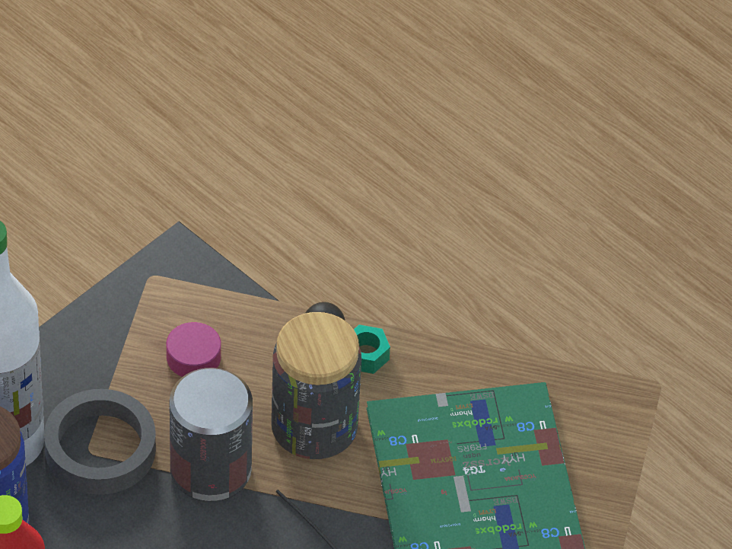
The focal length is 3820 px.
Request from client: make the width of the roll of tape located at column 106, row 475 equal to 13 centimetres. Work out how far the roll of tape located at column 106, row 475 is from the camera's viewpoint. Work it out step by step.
Actual span ≈ 10.1 cm
Edge pixels: (44, 442), (155, 442)
Apparent span = 155 - 44 = 111 px
Depth = focal length · actual span / apparent span = 3820 · 10.1 / 111 = 347.6 cm
